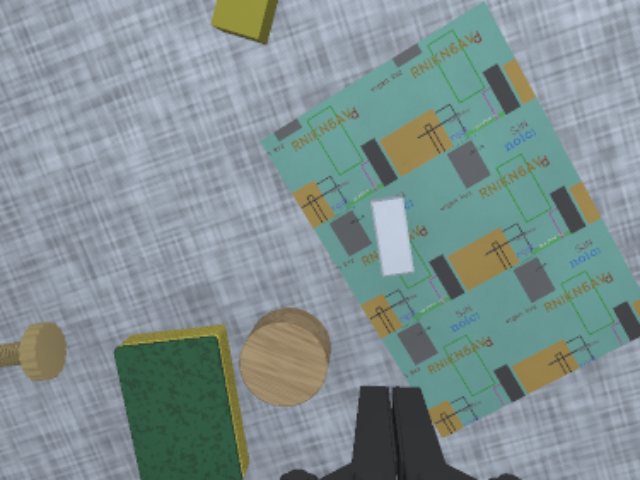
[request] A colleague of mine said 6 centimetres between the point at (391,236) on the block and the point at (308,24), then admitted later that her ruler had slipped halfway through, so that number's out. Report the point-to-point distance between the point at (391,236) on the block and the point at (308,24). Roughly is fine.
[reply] about 14 centimetres
